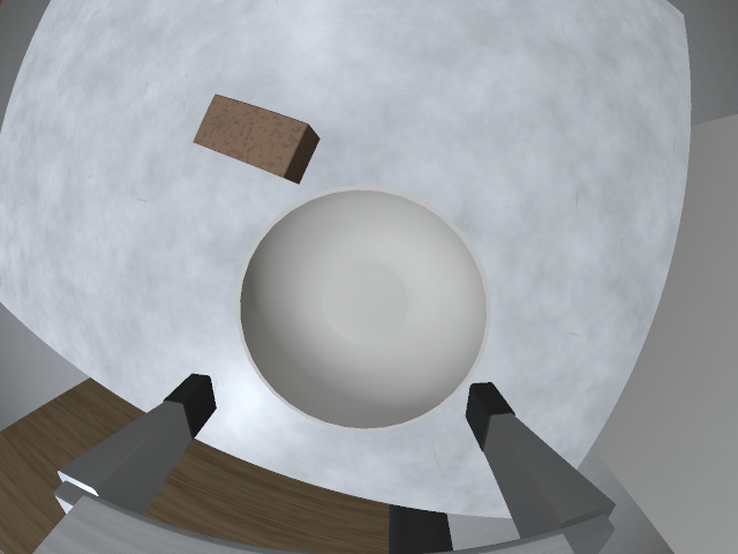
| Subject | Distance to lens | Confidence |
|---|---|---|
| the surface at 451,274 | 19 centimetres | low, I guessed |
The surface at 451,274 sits 21.4 centimetres from the camera.
